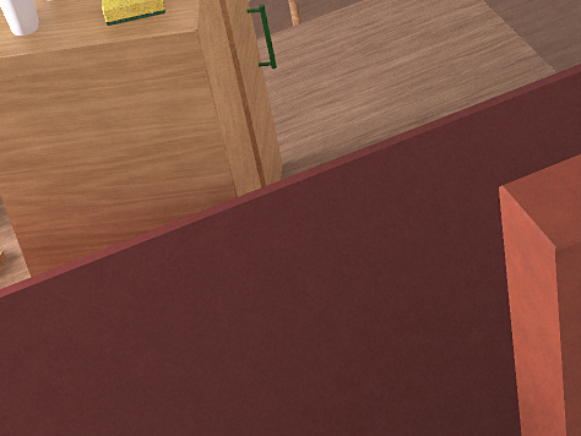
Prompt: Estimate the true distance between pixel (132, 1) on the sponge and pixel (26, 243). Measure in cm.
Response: Close to 52 cm.

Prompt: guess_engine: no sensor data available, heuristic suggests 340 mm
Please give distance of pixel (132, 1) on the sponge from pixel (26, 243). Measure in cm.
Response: About 52 cm, straight-line.

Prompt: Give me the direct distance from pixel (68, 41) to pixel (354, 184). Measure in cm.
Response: About 56 cm apart.

